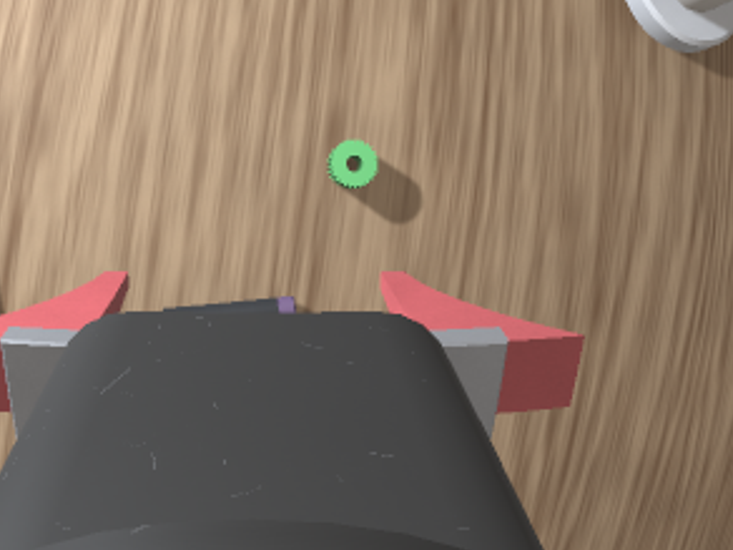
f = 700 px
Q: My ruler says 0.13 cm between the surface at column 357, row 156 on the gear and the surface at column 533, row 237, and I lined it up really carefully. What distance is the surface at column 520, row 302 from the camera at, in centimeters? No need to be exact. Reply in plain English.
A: Maybe 39 cm.
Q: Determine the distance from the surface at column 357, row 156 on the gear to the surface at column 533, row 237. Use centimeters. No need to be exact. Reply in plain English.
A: It looks closer to 11 cm, so I'd double-check that 0.13 cm.
